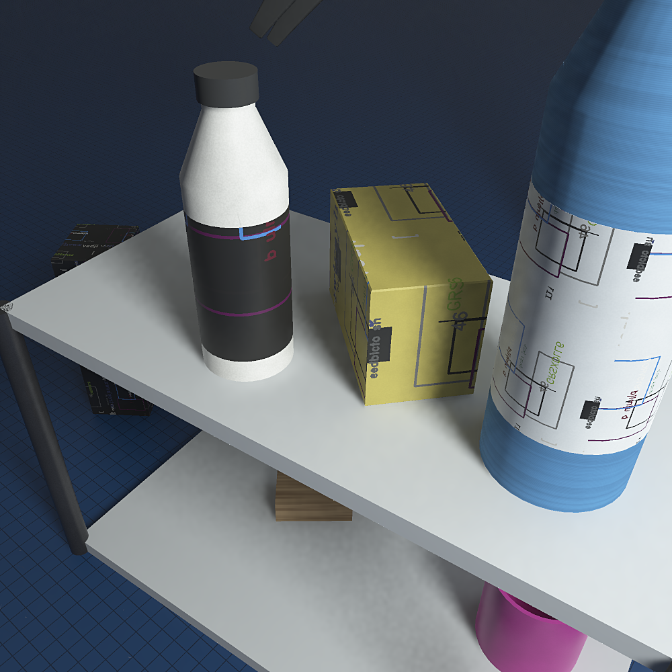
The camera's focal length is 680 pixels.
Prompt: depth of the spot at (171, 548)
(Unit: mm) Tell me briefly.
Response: 599 mm from the camera.

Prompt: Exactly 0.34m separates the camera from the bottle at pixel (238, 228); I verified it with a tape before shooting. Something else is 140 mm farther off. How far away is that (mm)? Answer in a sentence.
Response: That would be 480 mm.

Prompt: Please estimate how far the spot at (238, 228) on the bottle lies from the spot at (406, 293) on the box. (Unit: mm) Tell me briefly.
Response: Straight line: 90 mm.

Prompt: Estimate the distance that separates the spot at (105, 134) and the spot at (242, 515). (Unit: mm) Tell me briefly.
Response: 1060 mm

